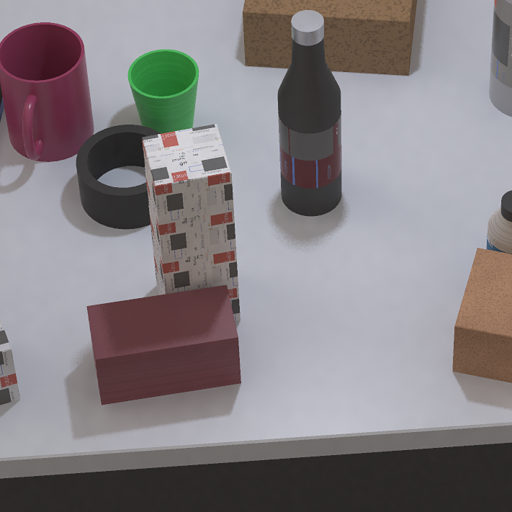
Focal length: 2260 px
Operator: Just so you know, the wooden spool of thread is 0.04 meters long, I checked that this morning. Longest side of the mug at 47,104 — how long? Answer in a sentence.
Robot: It's about 0.14 meters long.
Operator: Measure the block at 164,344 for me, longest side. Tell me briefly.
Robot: Probably 0.13 meters.
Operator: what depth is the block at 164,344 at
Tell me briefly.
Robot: Depth: 2.03 meters.
